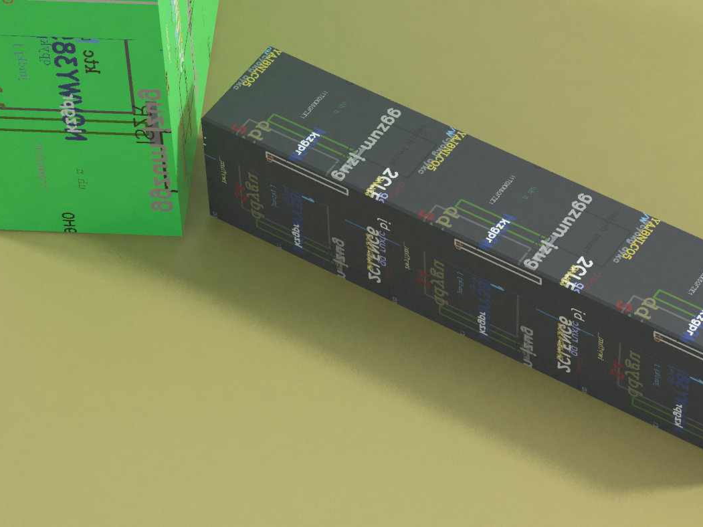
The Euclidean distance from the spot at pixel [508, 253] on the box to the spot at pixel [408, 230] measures 3 cm.
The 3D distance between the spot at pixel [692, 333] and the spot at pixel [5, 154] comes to 22 cm.
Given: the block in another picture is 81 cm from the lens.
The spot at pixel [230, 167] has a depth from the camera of 95 cm.
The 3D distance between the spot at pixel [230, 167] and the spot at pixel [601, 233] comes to 12 cm.
